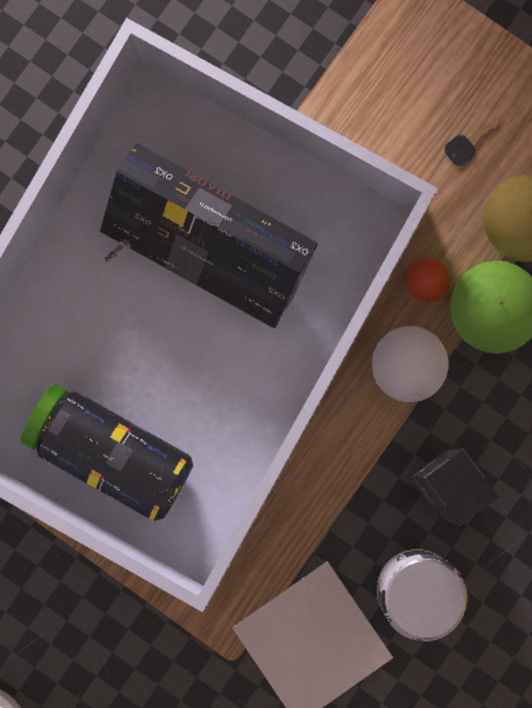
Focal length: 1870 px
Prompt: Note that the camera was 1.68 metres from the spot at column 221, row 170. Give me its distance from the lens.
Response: It's 1.68 metres, as stated.

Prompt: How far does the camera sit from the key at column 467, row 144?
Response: That's 1.68 metres.

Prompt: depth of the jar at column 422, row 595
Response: That's 1.54 metres.

